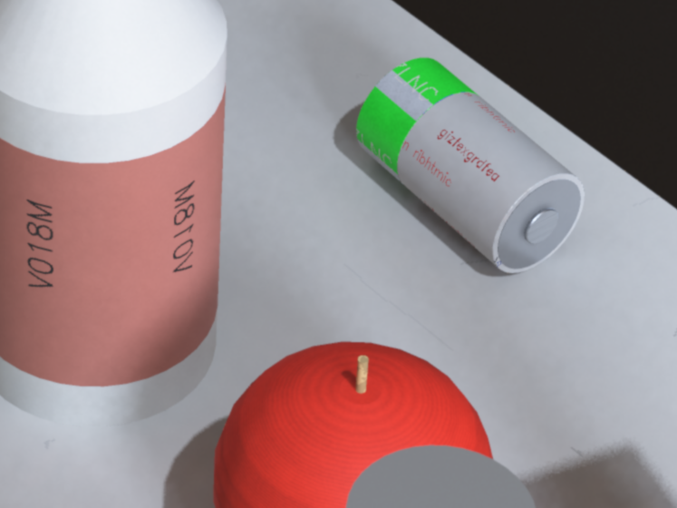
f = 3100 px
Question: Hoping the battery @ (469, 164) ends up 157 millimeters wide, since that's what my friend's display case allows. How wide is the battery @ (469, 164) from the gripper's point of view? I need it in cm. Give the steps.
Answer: Distance ≈ 85.9 cm
Edges: (430, 208), (508, 119)
Apparent span = √((508 - 430)² + (208 - 119)²) = 118 px
True span = distance · apparent span / focal length = 85.9 · 118 / 3100 = 3.3 cm
